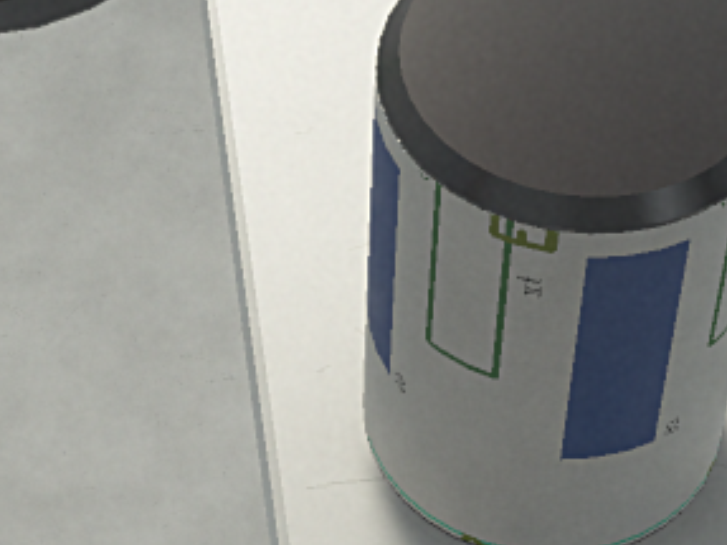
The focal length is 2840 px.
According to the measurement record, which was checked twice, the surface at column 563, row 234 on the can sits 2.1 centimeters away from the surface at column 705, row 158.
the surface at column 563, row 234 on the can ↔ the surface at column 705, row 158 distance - 2.1 centimeters.
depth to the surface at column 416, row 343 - 39.3 centimeters.
